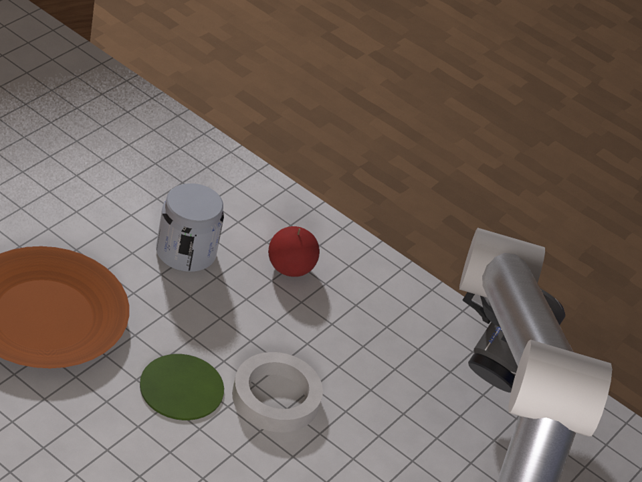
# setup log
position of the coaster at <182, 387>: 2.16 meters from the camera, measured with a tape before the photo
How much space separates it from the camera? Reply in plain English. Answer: It's 2.16 meters.
